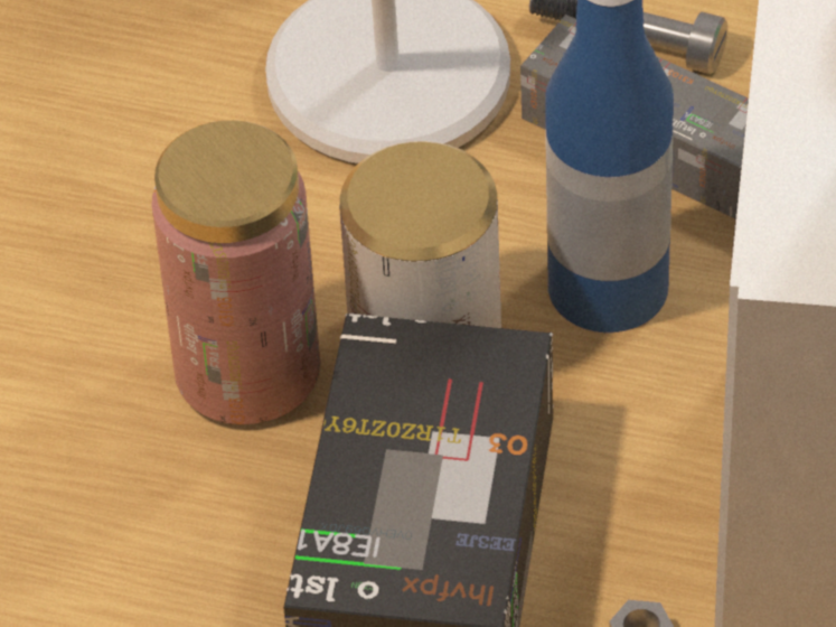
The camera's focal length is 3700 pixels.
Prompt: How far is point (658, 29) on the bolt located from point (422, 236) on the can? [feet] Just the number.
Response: 0.9

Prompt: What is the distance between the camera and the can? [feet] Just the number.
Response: 5.6

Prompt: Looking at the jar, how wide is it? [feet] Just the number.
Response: 0.2

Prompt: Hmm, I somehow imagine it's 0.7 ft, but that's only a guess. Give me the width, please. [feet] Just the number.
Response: 0.2

